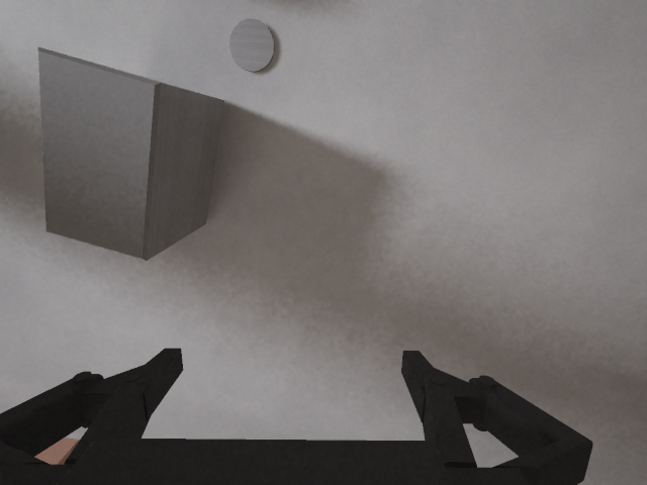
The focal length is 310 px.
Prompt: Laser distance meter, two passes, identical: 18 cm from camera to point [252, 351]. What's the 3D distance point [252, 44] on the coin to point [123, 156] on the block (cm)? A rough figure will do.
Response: 7

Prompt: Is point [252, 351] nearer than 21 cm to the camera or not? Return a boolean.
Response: True

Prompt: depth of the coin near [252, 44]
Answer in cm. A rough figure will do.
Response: 13

